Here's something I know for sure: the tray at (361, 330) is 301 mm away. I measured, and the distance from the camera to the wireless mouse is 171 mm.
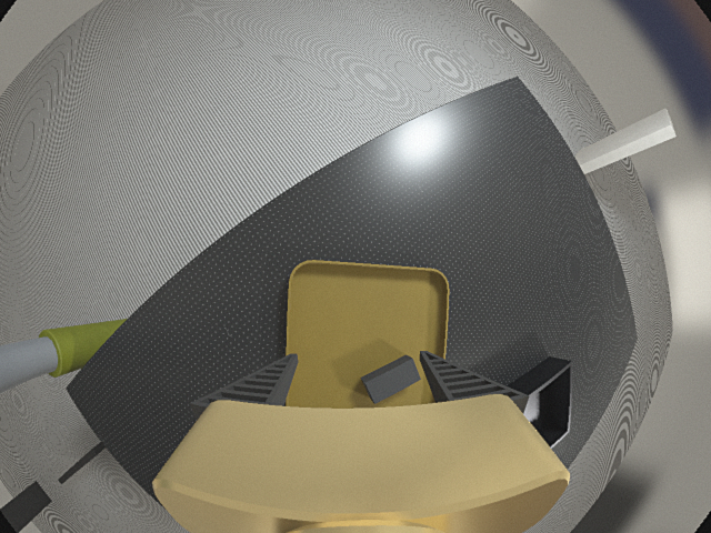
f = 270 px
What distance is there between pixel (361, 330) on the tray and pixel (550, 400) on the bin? Straight line: 397 mm.
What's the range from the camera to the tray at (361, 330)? It's 301 mm away.
